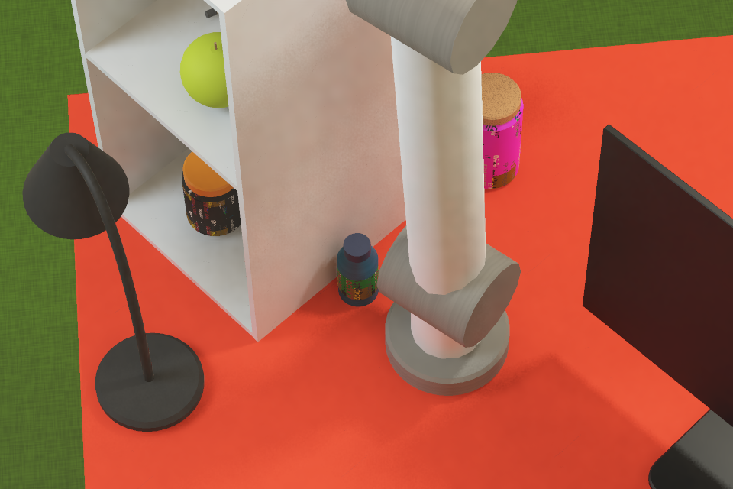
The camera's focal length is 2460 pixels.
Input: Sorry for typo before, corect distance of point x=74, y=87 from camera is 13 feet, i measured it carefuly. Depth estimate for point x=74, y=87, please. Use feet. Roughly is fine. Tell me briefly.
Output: 13 feet.
